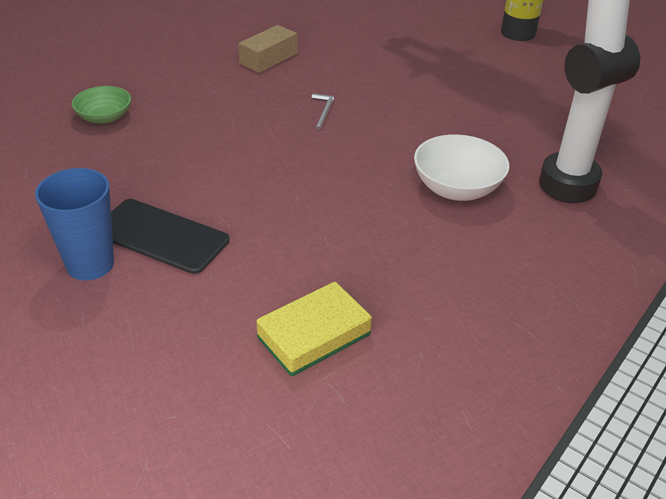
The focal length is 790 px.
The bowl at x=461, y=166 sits 105.8 centimeters from the camera.
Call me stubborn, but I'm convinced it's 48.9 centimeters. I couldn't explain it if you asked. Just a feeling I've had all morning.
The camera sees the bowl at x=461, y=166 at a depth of 105.8 centimeters.
